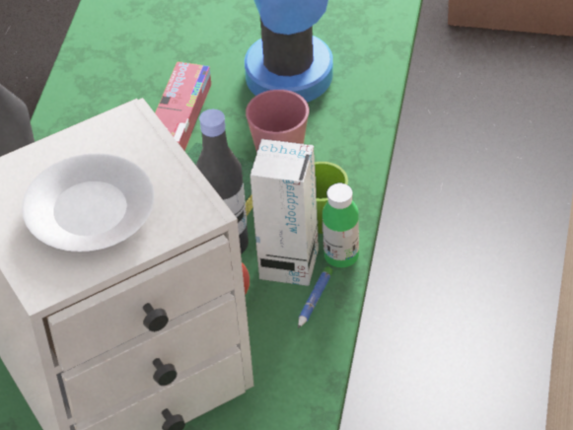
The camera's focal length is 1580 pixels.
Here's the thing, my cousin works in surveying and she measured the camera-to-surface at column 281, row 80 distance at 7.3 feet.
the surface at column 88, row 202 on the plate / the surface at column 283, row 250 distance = 1.1 feet.
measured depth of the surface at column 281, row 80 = 7.3 feet.
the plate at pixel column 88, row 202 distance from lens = 5.6 feet.
